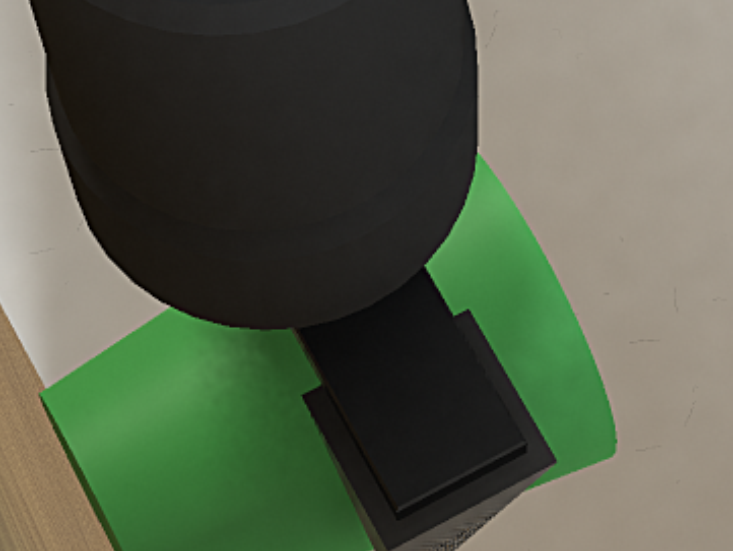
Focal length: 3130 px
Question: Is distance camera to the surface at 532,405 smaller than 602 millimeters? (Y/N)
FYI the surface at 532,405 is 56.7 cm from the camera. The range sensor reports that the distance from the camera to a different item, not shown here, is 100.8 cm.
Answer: Y

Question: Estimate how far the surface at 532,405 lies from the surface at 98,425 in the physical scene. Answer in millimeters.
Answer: It comes to 78 millimeters.

